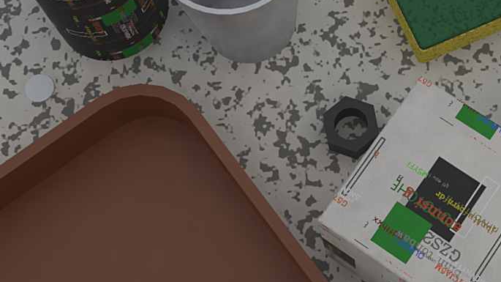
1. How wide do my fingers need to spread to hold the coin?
Something like 1.9 centimetres.
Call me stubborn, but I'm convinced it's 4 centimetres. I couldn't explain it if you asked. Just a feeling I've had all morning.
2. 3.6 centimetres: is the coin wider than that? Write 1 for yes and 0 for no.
0
